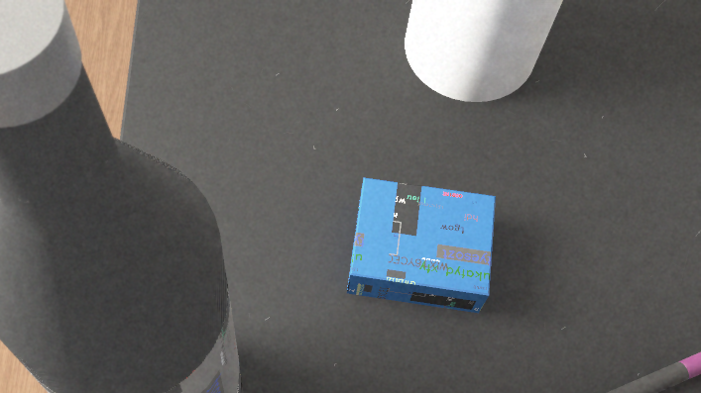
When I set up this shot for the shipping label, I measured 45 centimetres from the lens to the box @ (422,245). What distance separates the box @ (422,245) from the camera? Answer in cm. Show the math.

Distance from the camera ≈ 45.0 cm (your figure)
There's nothing to calculate: the depth is 45.0 cm.
